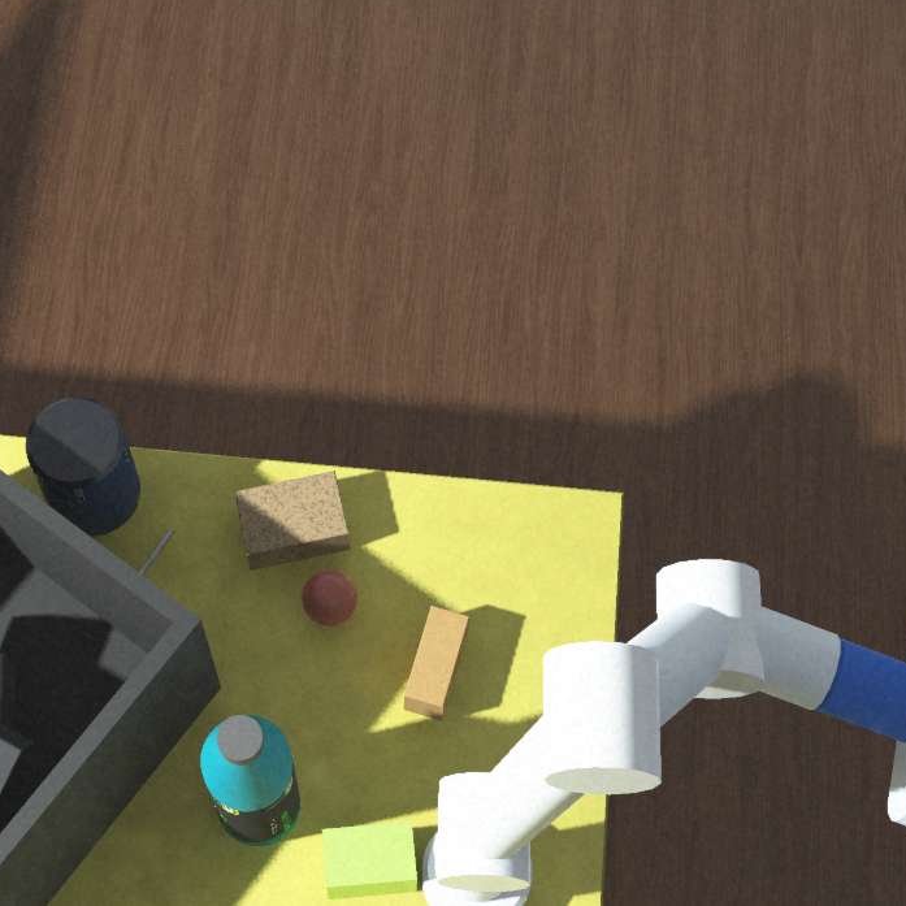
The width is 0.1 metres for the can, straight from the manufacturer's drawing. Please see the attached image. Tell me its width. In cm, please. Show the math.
Actual size ≈ 10.0 cm (from the question)
No estimate is needed, so the answer is 10.0 cm.
